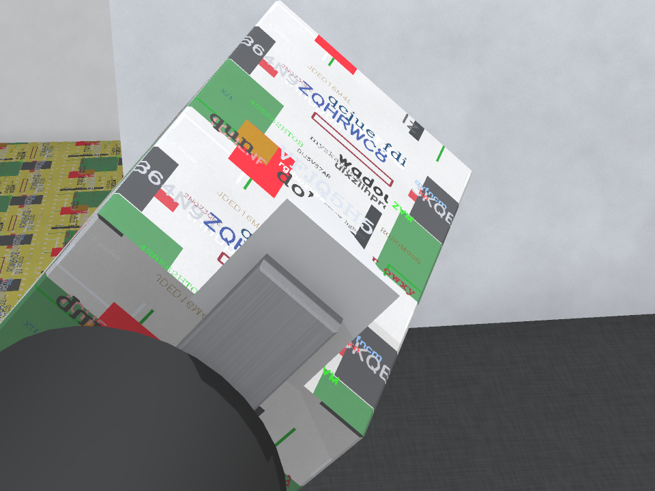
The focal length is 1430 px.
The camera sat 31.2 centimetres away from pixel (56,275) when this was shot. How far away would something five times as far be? 156 centimetres
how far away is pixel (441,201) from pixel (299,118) roughly 4.9 centimetres
